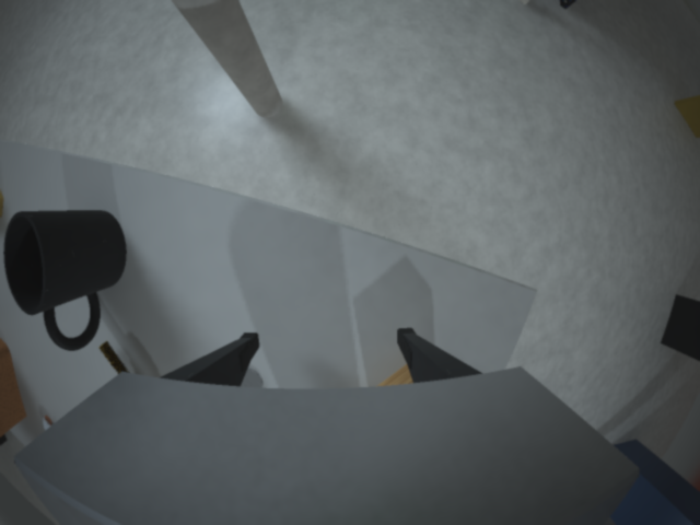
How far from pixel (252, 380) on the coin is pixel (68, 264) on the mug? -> 158 mm
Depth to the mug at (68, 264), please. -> 120 mm
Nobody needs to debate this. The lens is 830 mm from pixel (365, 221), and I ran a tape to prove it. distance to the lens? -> 830 mm
